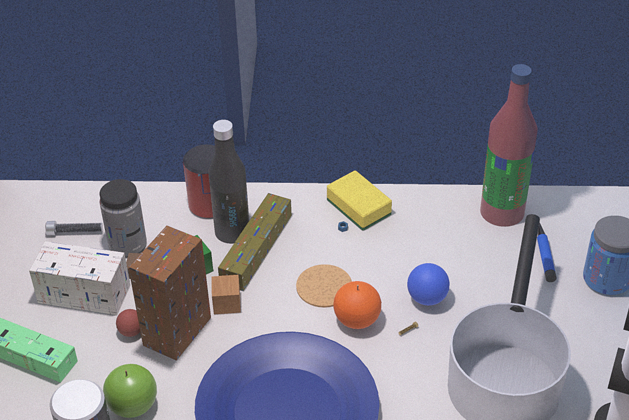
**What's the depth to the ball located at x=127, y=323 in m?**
Estimated at 1.73 metres.

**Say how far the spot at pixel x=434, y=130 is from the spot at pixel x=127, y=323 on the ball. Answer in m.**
Roughly 1.87 metres in a straight line.

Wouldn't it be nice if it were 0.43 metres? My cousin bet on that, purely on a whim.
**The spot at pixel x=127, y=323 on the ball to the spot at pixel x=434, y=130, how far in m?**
My estimate is 1.87 metres.

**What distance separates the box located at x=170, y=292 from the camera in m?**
That's 1.63 metres.

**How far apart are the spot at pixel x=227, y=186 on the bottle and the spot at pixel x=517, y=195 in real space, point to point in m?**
Roughly 0.48 metres in a straight line.

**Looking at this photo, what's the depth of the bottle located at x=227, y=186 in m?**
Looks like 1.82 metres.

